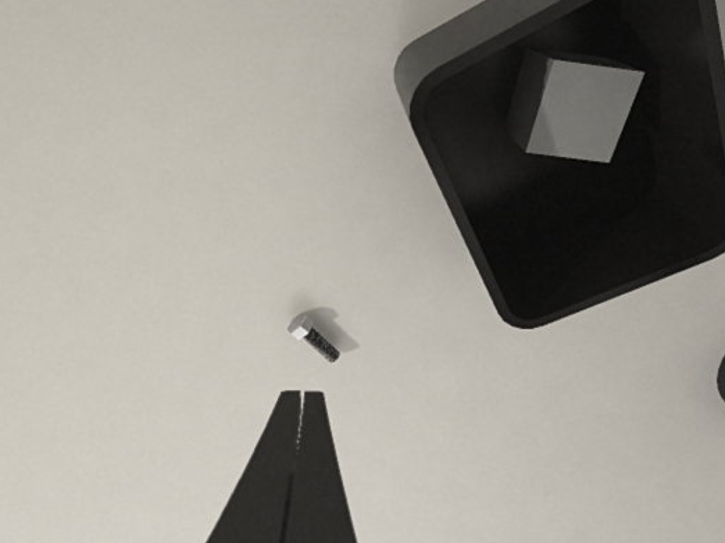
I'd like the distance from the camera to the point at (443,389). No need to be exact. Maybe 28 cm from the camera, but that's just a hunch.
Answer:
About 32 cm
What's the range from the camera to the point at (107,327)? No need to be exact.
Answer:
About 29 cm
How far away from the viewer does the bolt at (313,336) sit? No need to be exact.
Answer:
About 29 cm
